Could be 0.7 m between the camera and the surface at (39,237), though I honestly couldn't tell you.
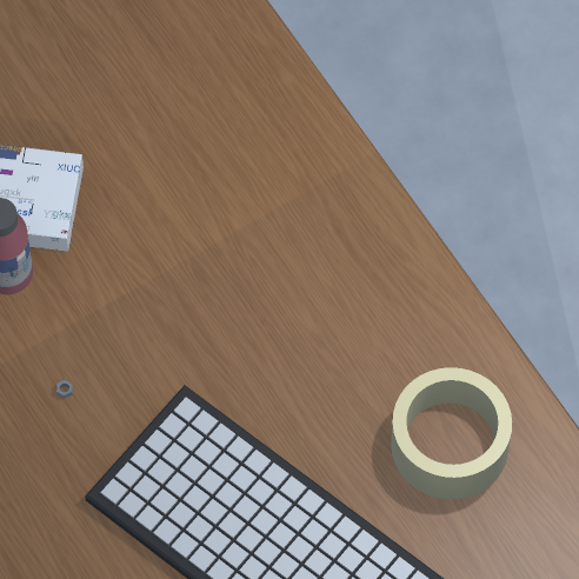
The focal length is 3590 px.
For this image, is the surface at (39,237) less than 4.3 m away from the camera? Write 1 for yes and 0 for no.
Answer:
1
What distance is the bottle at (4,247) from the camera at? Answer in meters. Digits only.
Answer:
3
